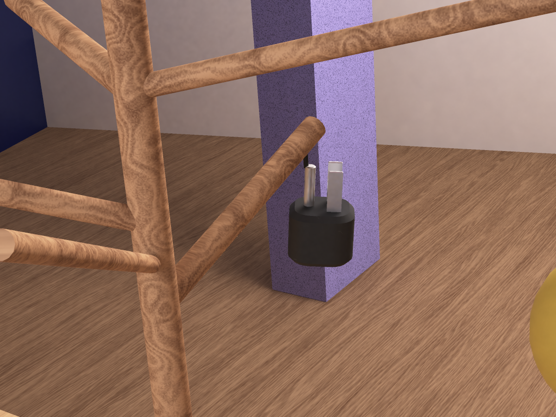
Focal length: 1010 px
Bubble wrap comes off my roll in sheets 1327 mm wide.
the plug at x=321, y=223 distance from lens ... 436 mm.
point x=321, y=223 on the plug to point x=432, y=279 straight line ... 2334 mm.
